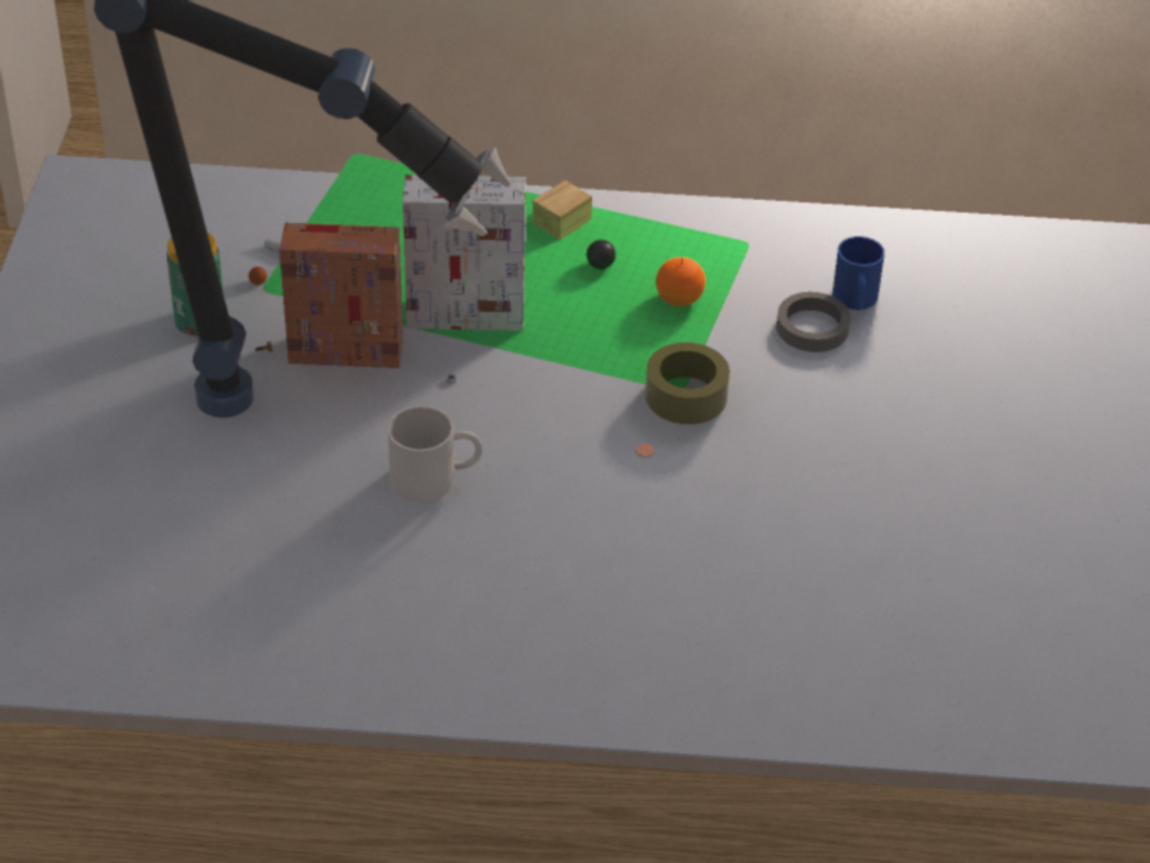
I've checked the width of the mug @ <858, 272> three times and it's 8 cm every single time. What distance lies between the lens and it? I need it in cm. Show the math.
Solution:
Real size ≈ 8.0 cm (as stated)
Opposite edges: (836, 269), (880, 276)
Size in pixels = √((880 − 836)² + (276 − 269)²) = 45 px
Focal length ≈ 2350 px
Distance from the camera = focal length × real size / size in pixels = 2350 × 8.0 / 45 = 417.8 cm
